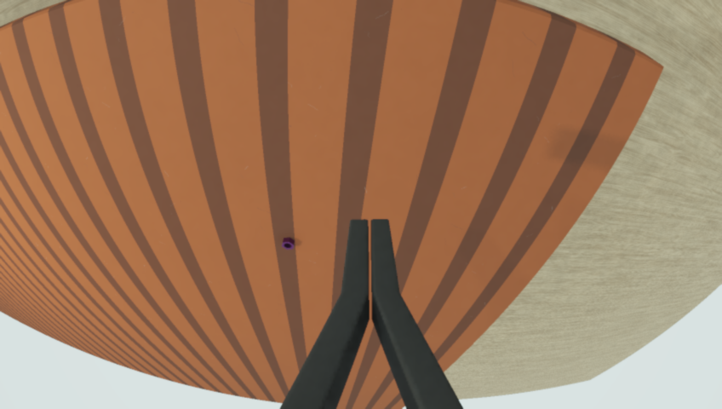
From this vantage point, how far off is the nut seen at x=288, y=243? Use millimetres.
266 millimeters

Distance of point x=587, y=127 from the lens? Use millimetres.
184 millimeters

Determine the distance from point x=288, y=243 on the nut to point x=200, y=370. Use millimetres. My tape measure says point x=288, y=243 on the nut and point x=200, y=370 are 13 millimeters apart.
Roughly 562 millimeters. The 13 millimeters figure must have the wrong number or unit.

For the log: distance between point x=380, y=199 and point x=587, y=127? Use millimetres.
157 millimeters

